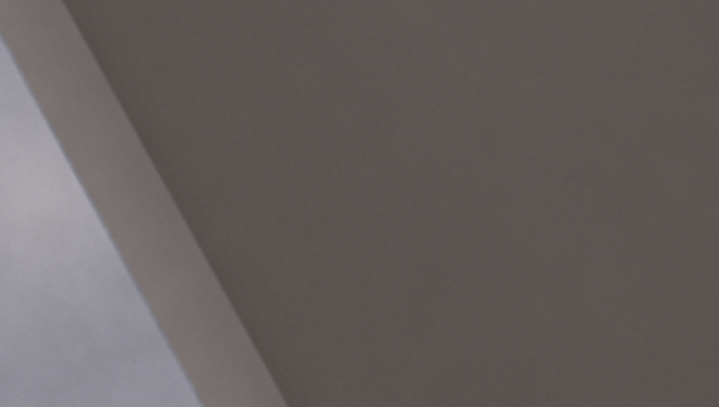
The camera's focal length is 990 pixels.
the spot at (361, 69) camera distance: 768 millimeters
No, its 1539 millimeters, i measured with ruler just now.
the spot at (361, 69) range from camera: 1539 millimeters
